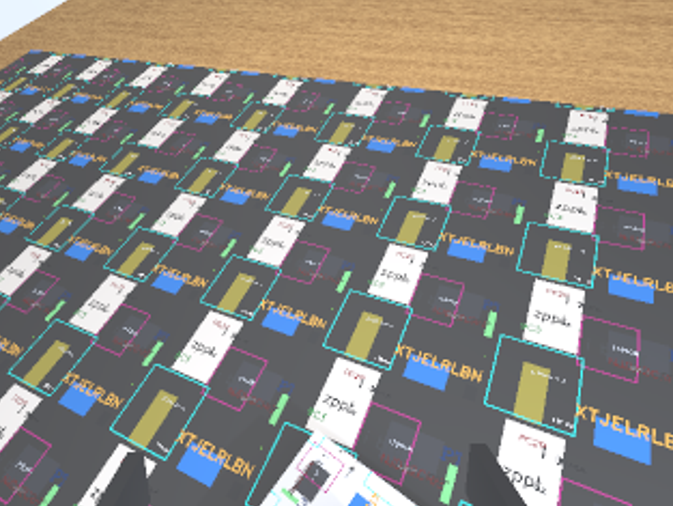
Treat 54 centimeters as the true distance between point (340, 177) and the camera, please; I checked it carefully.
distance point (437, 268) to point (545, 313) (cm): 11
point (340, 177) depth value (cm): 54
